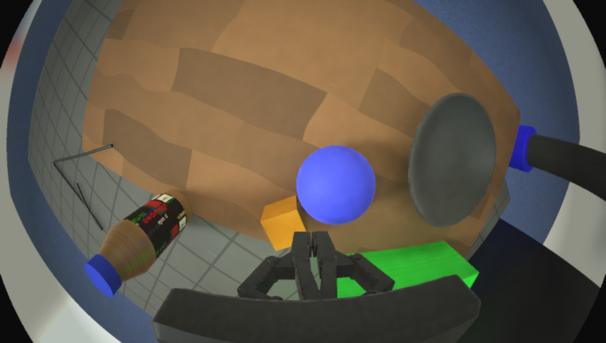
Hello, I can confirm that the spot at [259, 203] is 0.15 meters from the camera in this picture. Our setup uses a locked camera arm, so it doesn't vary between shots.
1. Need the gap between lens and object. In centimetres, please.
15 centimetres
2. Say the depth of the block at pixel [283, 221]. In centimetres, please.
around 12.7 centimetres
